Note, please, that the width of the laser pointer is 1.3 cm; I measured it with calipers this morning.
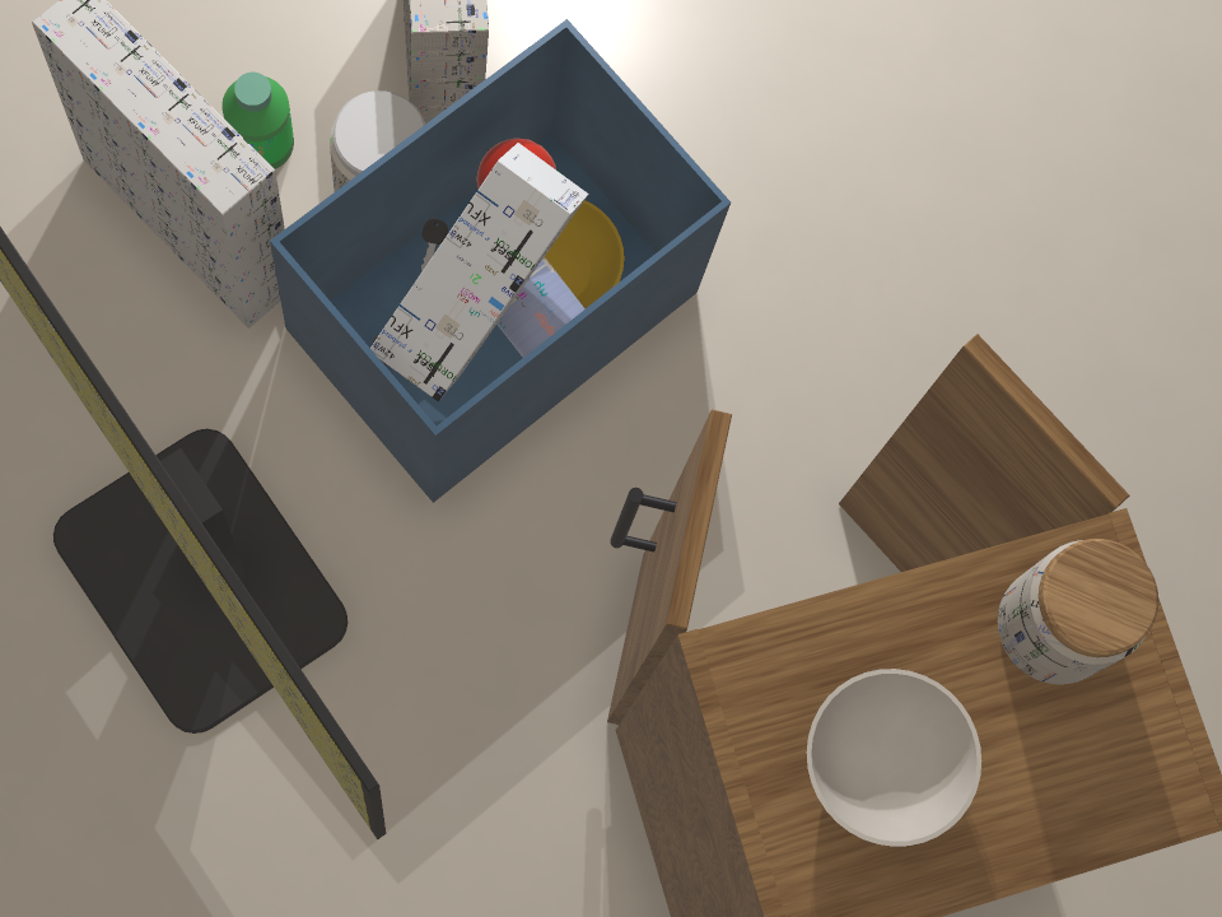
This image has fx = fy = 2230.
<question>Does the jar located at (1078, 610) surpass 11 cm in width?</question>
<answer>No</answer>
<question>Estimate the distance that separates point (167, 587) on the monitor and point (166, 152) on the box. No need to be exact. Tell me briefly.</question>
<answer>roughly 38 cm</answer>
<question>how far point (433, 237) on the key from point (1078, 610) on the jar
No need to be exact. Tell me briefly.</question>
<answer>73 cm or so.</answer>
